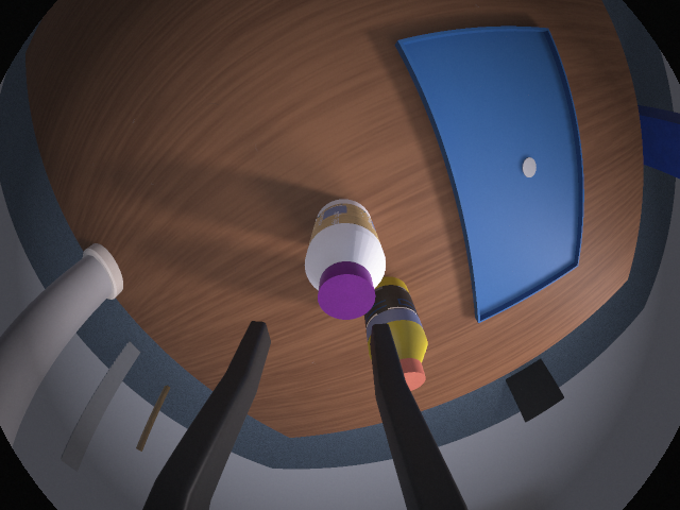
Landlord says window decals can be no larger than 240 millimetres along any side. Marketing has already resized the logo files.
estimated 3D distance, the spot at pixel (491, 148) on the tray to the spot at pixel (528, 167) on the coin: 52 millimetres
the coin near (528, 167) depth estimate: 175 millimetres
